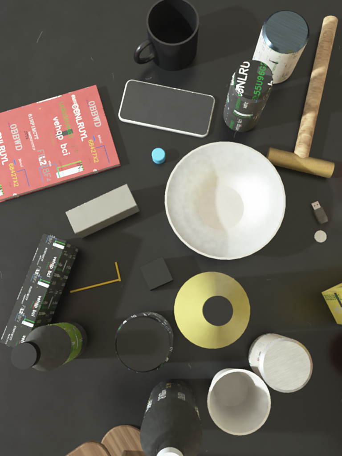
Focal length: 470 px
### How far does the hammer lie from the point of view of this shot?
799 mm

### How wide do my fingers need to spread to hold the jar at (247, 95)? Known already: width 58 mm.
58 mm

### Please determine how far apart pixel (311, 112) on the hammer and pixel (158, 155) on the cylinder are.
270 mm

